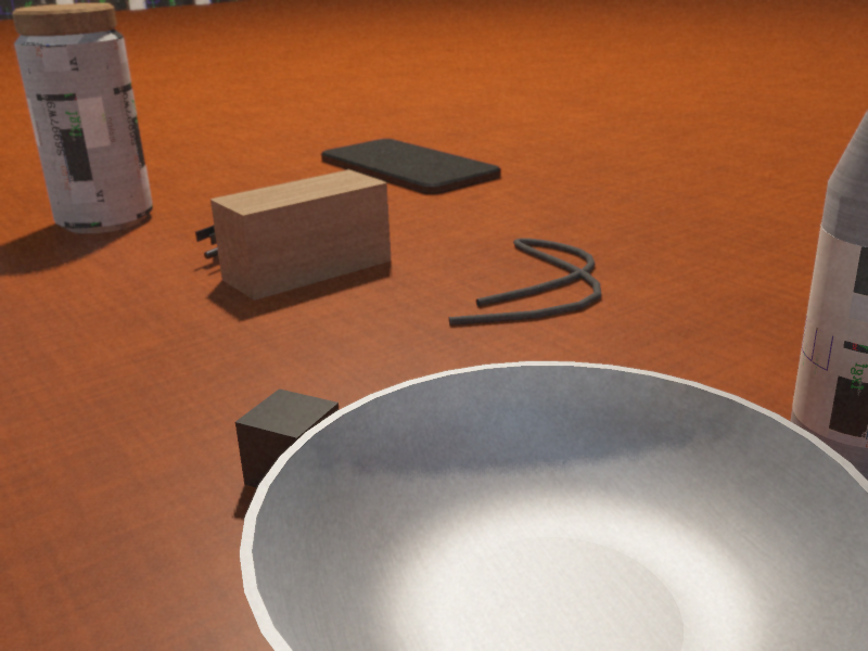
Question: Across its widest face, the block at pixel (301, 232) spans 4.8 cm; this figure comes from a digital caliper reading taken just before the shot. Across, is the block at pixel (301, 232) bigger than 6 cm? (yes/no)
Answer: No.

